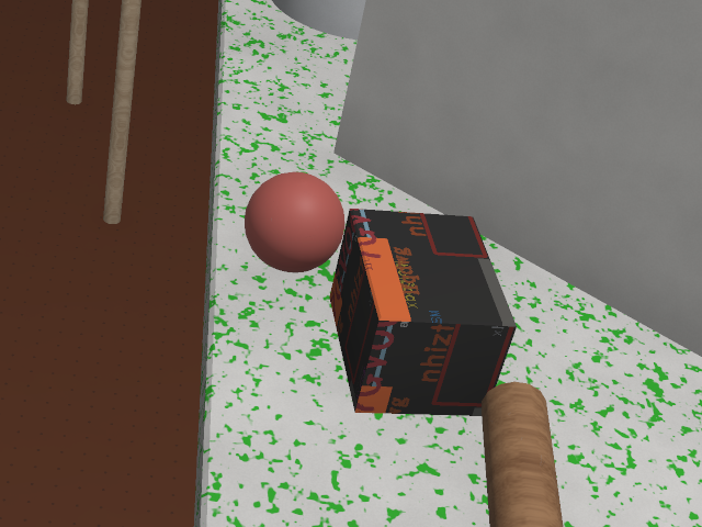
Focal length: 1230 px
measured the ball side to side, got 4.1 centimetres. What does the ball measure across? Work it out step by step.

Actual span = 4.1 cm (as stated)
No estimate is needed, so the answer is 4.1 cm.
